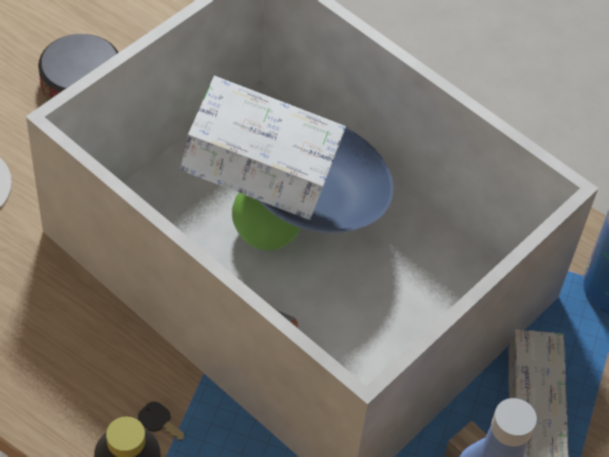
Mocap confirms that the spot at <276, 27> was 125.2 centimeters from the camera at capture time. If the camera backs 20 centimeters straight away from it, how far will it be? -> That comes to 145.2 centimeters.
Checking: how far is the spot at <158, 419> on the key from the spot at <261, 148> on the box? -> 22.4 centimeters
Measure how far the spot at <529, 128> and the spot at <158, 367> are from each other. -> It comes to 119.5 centimeters.
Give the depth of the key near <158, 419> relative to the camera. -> Depth: 111.2 centimeters.
